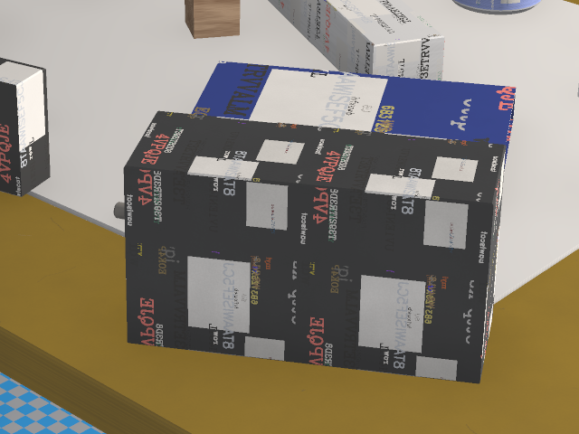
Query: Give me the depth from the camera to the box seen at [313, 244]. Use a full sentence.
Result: The box seen at [313, 244] sits 89.5 centimetres from the camera.
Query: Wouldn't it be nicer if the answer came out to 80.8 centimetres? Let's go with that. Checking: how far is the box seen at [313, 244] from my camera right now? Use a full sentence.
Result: The camera depth at the box seen at [313, 244] is 89.5 centimetres.
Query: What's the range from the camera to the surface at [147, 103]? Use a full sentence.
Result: Along the camera's viewing axis, the surface at [147, 103] is 117.6 centimetres out.
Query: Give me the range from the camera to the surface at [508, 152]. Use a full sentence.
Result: The surface at [508, 152] is at a depth of 112.7 centimetres.
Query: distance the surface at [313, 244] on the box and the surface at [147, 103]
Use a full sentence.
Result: The direct distance between the surface at [313, 244] on the box and the surface at [147, 103] works out to 30.8 centimetres.
